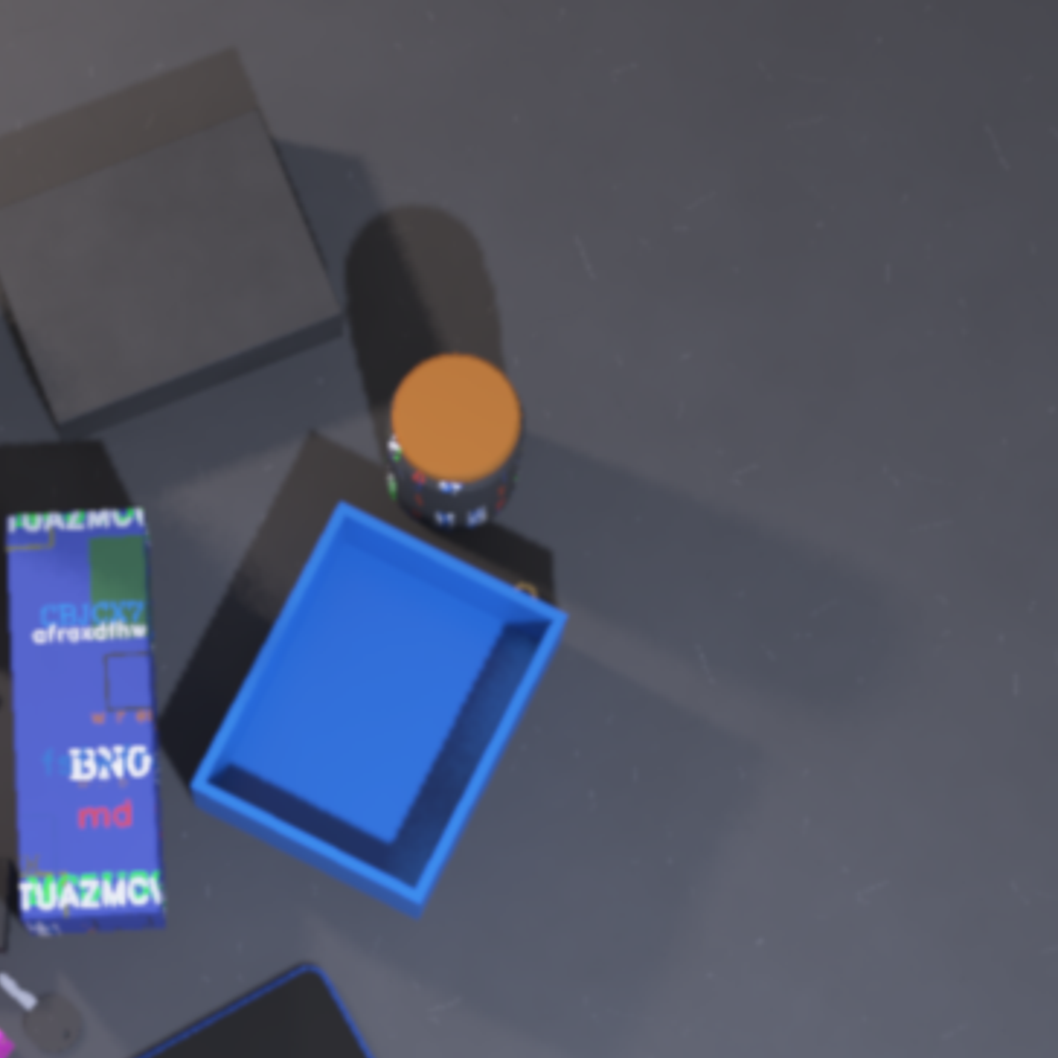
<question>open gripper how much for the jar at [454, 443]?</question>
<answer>0.2 ft</answer>
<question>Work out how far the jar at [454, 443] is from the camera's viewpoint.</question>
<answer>6.6 ft</answer>
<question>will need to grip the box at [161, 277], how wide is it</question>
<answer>0.5 ft</answer>
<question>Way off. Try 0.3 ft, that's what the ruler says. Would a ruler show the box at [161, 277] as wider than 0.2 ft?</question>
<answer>yes</answer>
